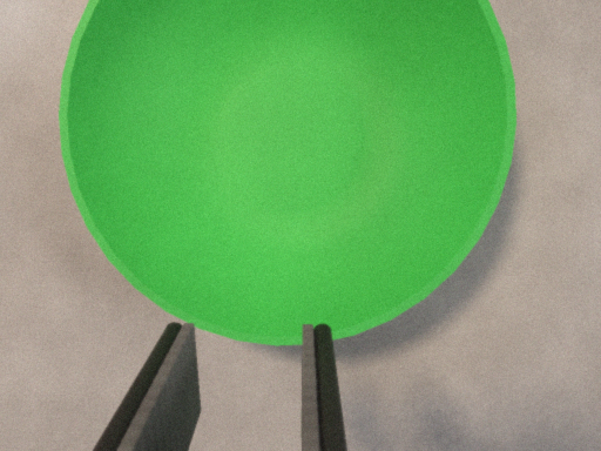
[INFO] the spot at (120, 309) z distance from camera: 18 cm.
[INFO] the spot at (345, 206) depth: 16.9 cm.
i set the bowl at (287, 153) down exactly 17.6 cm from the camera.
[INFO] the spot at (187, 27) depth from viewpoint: 16.3 cm.
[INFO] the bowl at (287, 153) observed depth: 17.6 cm.
